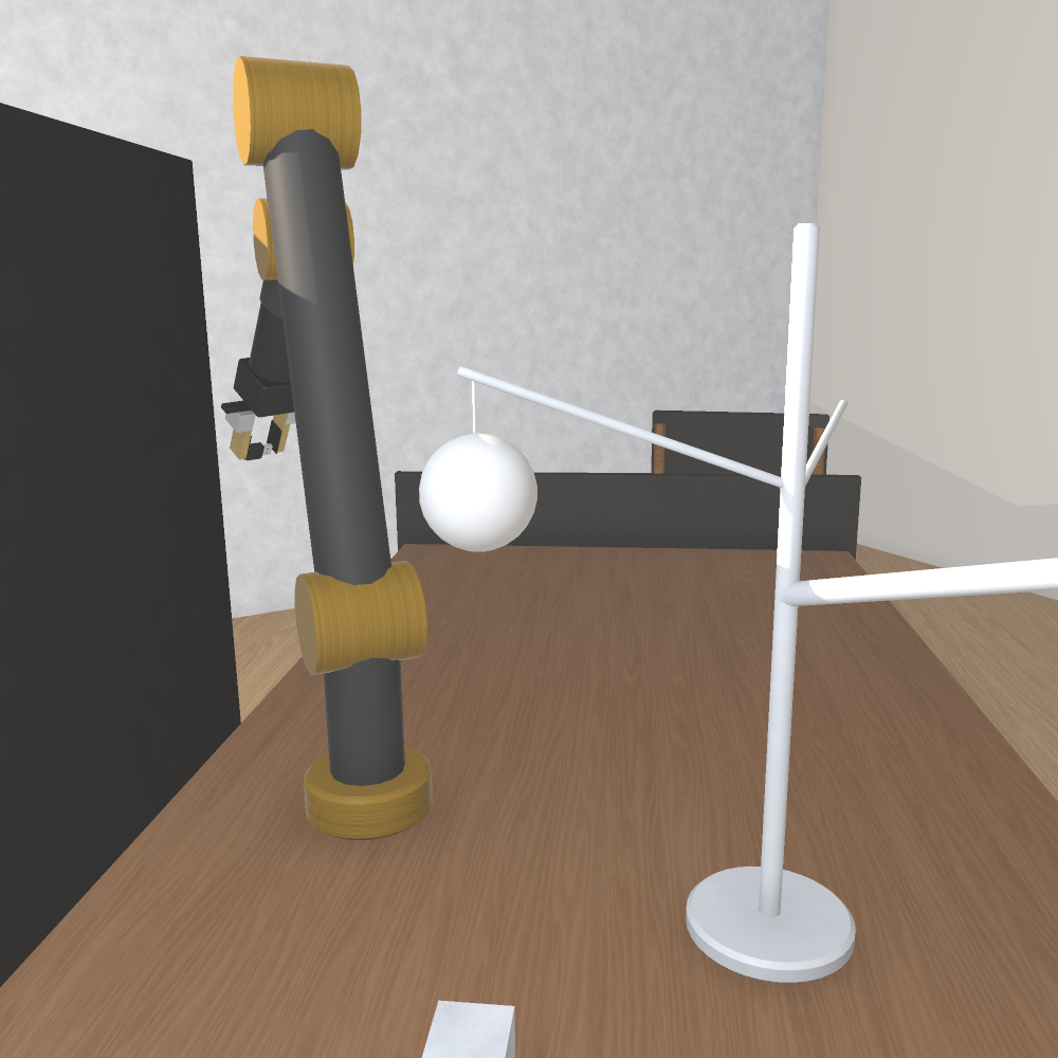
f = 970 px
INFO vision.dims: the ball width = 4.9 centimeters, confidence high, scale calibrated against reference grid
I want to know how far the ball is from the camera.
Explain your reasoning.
Physical size ≈ 4.9 cm (as stated)
Endpoints: (419, 493), (536, 493)
Apparent size = 536 - 419 = 117 px
Depth = focal length · physical size / apparent size = 970 · 4.9 / 117 = 40.6 cm
